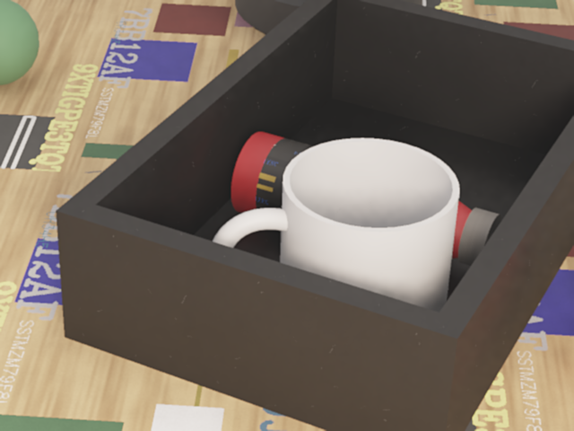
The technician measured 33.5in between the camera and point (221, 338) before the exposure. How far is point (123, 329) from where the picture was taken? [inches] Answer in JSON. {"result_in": 34.9}
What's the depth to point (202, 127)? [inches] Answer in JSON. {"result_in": 38.5}
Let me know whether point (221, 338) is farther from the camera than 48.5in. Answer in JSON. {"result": false}
